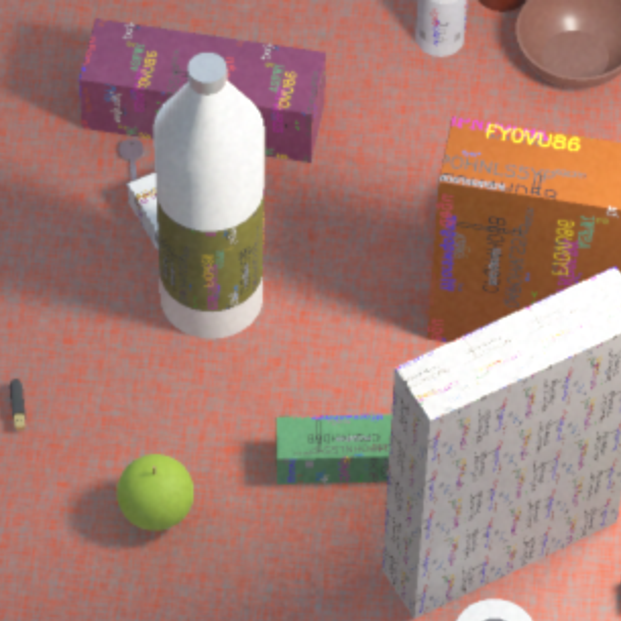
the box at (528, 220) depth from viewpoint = 2.75m
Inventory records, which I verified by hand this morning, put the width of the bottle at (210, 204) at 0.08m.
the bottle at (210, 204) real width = 0.08m
